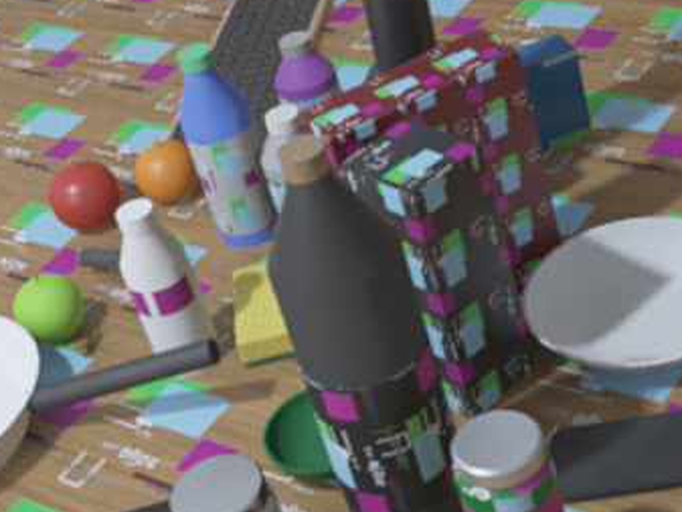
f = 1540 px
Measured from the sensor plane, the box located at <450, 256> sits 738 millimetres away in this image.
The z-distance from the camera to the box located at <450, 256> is 738 millimetres.
